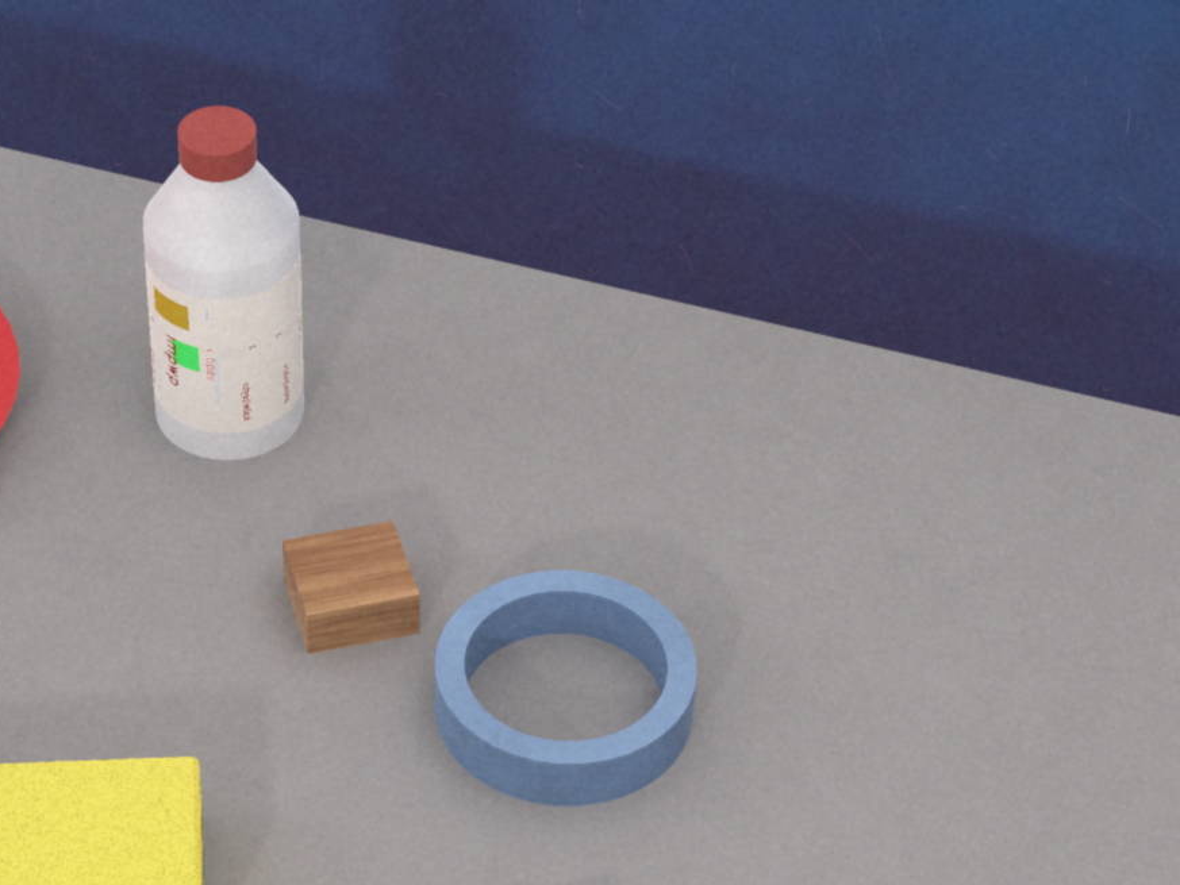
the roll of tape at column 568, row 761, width 0.1 m
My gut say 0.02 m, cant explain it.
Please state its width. 0.1 m
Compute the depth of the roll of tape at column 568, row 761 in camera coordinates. 1.28 m
